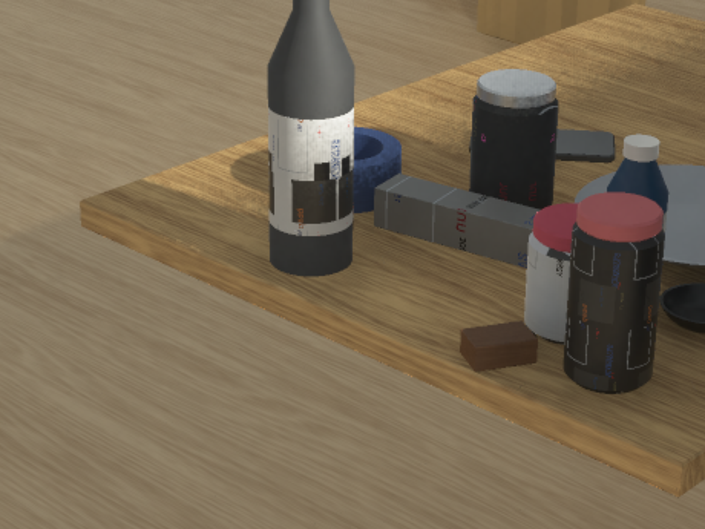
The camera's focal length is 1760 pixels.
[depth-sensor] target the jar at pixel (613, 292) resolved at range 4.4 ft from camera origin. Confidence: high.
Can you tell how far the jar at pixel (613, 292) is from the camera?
4.4 ft

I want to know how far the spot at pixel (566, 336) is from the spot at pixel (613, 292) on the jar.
0.2 ft

